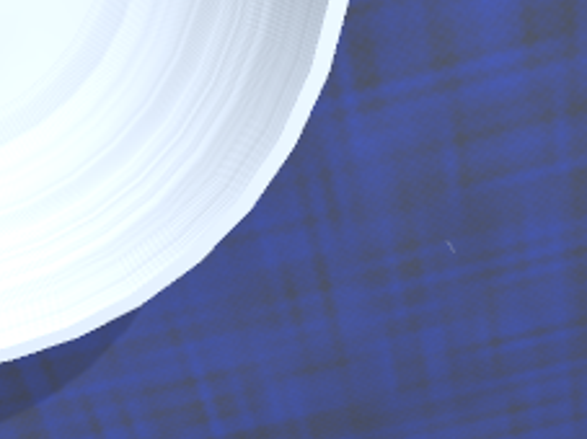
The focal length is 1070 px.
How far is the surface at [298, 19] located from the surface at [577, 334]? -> 11.6 cm
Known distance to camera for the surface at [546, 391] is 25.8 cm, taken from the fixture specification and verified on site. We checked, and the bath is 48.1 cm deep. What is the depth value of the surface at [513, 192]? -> 22.7 cm
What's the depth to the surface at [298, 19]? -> 17.1 cm
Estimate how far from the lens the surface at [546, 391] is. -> 25.8 cm
